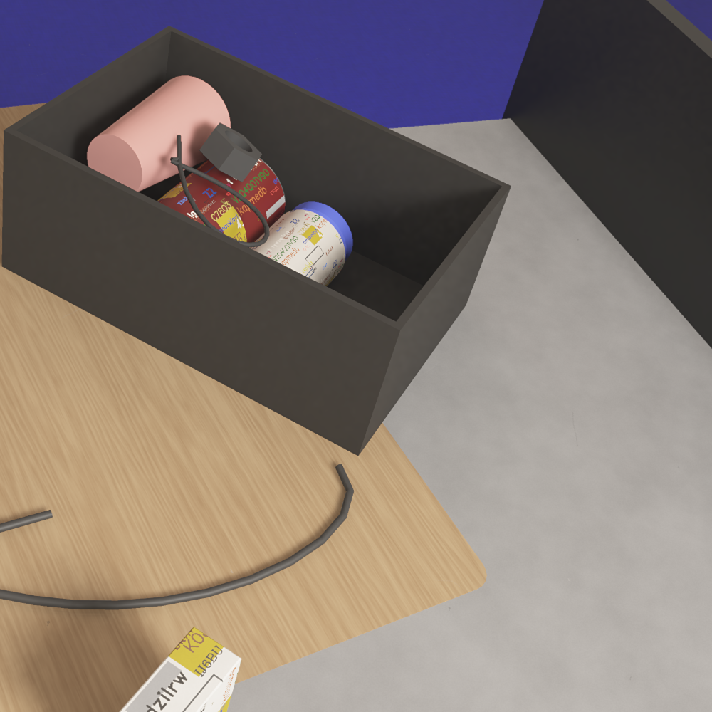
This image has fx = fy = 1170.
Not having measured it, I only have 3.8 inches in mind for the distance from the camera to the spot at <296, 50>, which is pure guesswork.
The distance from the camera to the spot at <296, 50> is 99 inches.
